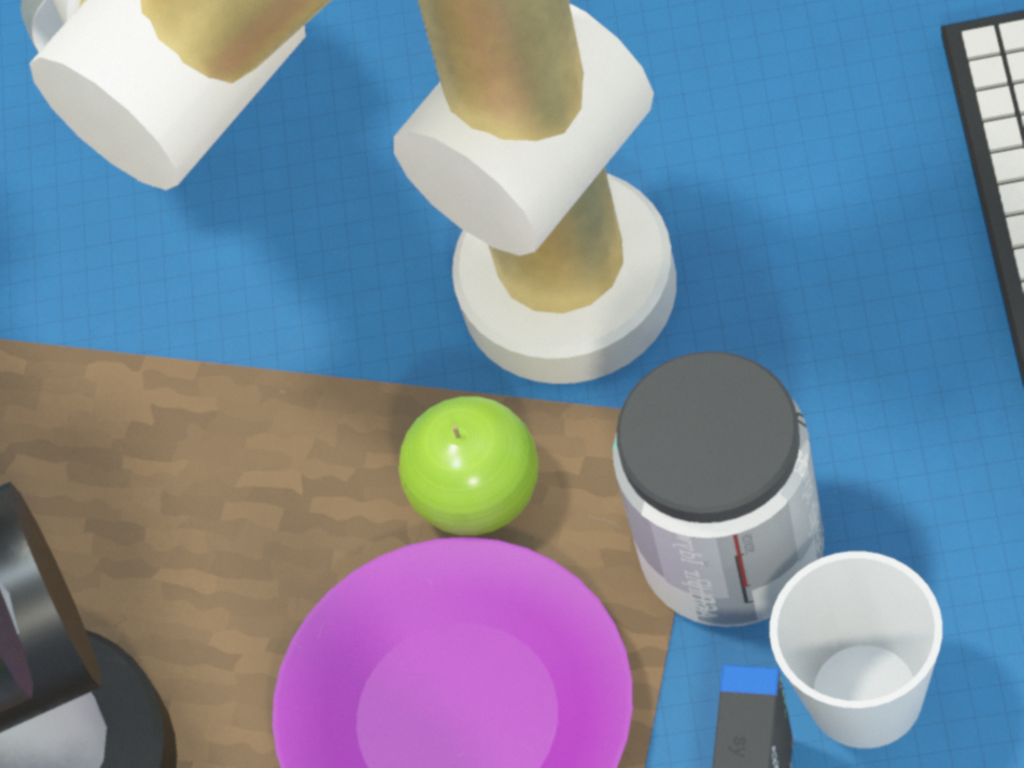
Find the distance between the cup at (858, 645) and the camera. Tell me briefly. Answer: Somewhere near 1.49 m.
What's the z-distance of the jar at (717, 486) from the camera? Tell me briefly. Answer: 1.41 m.
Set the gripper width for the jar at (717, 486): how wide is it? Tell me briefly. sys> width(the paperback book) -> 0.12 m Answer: Approximately 0.09 m.
